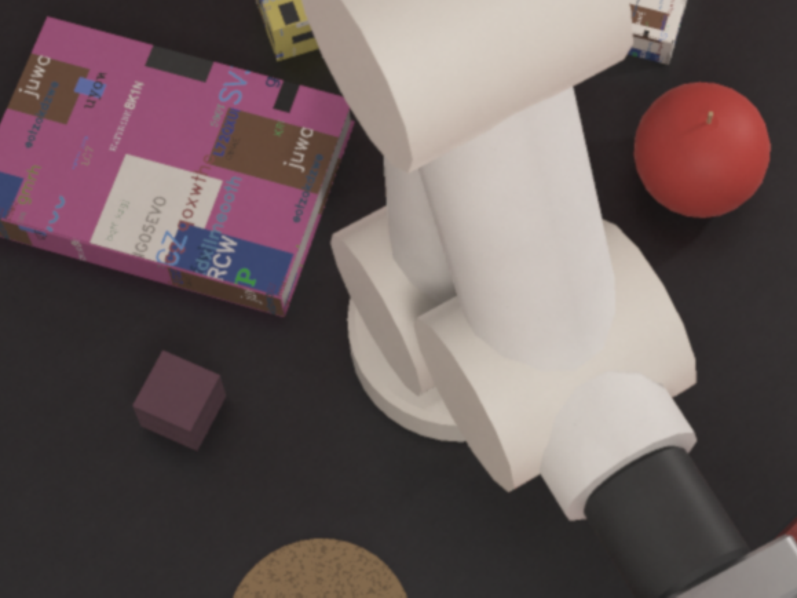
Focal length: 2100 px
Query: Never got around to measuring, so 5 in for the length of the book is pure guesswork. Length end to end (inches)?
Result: 7
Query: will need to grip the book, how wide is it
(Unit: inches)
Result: 5
